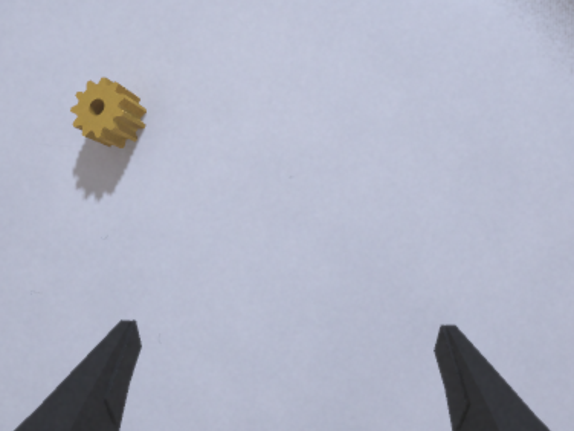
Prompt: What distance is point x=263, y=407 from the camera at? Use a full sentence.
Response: The camera is separated from point x=263, y=407 by 180 mm.

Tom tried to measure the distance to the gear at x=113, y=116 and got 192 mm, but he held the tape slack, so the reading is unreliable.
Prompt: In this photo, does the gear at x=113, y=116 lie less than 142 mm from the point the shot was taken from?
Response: no

